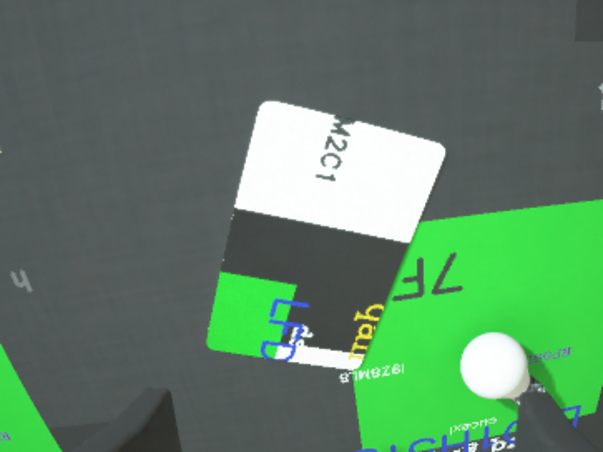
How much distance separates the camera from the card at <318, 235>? About 0.175 m from the camera.
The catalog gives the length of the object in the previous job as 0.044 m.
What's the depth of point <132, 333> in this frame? 0.189 m, roughly.
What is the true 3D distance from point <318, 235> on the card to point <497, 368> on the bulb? Just about 0.073 m.
